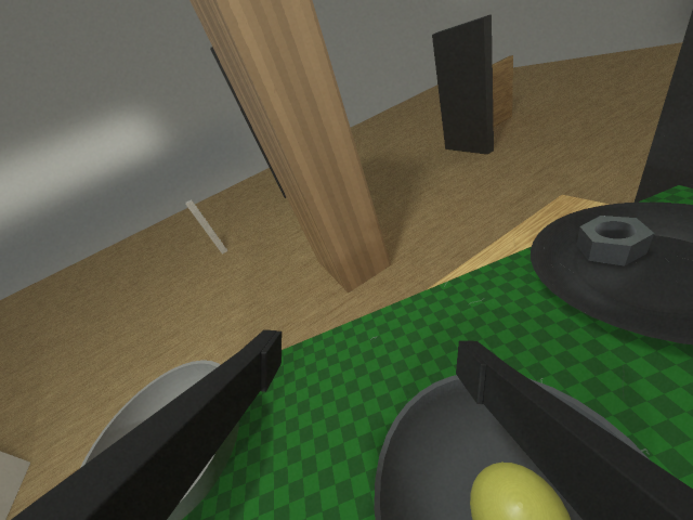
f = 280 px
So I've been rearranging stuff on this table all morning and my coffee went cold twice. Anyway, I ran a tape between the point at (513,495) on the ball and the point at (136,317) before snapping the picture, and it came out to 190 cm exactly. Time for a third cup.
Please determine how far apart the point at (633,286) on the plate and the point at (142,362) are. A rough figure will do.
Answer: About 156 cm.
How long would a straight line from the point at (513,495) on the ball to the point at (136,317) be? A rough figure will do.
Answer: 190 cm.
